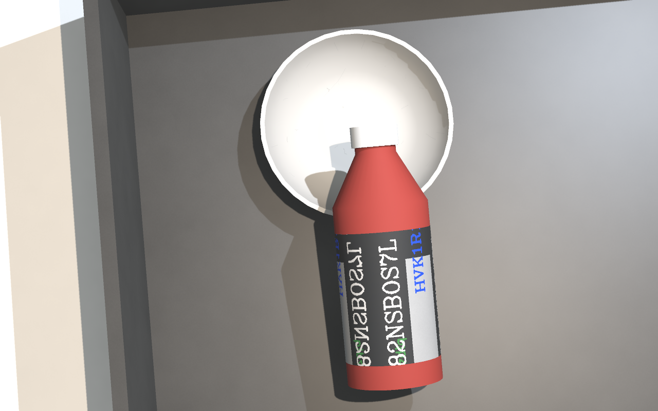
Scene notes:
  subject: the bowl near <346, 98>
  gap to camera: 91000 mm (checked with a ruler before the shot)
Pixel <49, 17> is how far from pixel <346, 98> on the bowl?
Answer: 217 mm
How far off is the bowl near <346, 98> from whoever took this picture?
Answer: That 91000 mm doesn't fit this picture. I'd estimate 857 mm.
